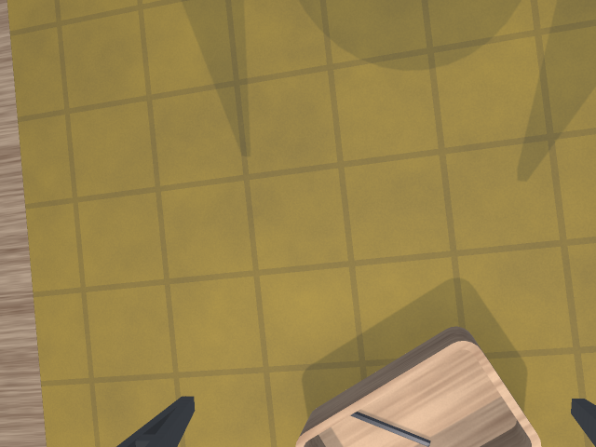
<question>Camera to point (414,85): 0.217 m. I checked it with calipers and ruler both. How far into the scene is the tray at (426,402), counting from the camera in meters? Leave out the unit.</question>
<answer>0.211</answer>
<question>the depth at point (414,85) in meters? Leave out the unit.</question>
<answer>0.217</answer>
